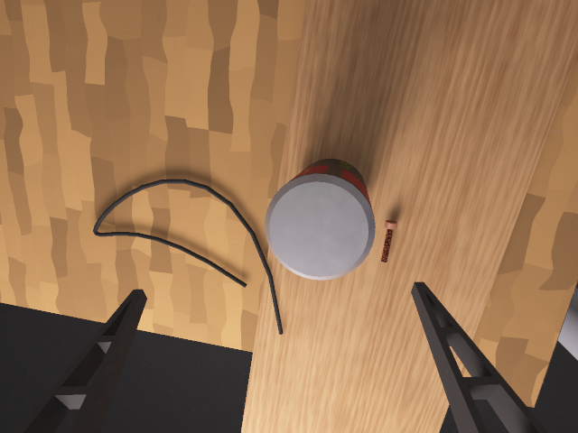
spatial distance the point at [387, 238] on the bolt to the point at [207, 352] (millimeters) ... 1314
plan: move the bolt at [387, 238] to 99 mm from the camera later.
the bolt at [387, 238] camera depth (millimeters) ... 300
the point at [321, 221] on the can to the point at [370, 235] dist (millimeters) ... 29
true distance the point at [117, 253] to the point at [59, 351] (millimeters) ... 1608
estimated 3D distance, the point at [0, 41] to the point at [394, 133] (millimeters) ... 402
